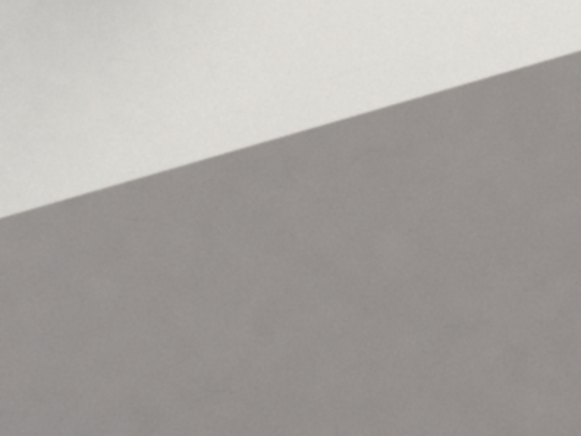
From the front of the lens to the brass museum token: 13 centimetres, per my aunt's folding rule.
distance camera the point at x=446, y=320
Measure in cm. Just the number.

138

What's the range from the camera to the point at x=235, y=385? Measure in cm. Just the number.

139

